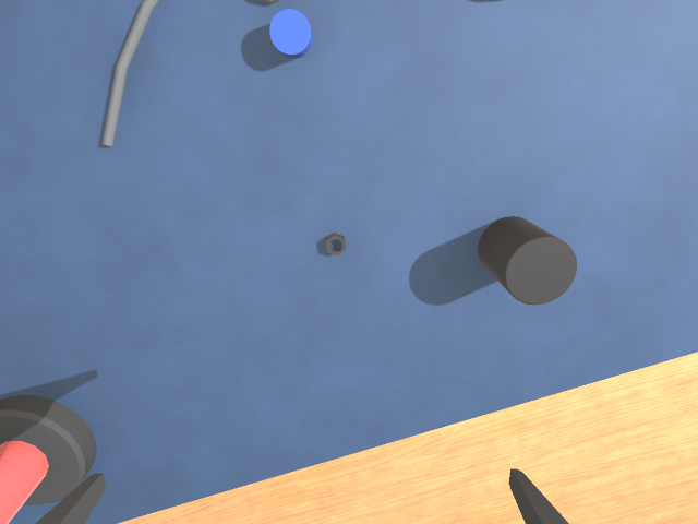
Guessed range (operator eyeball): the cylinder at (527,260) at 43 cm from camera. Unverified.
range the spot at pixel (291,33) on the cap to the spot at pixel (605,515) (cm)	180.2
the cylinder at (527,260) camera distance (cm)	25
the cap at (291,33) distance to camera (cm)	23.4
